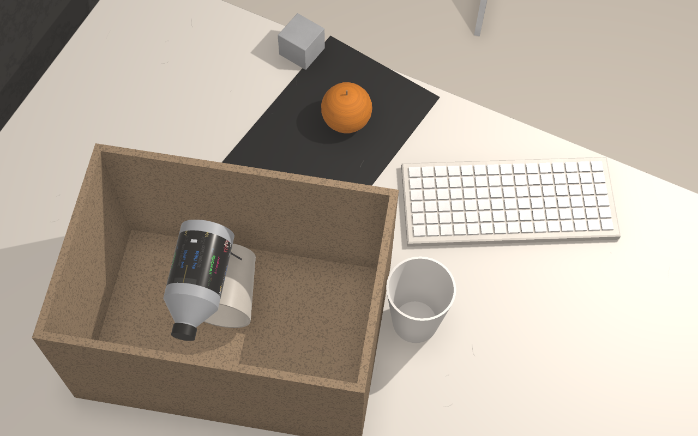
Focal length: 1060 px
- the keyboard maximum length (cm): 30
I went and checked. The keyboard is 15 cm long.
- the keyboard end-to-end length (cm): 15
